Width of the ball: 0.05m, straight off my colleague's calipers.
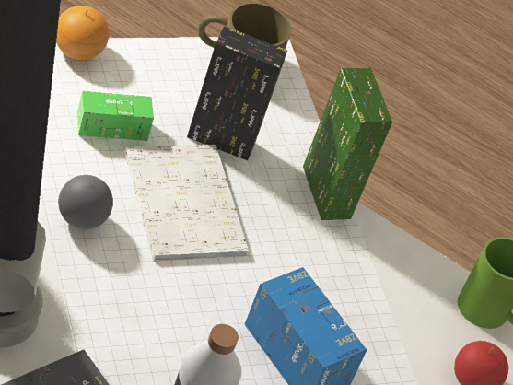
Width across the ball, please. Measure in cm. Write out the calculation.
True size ≈ 5.0 cm (as stated)
So the width is 5.0 cm.
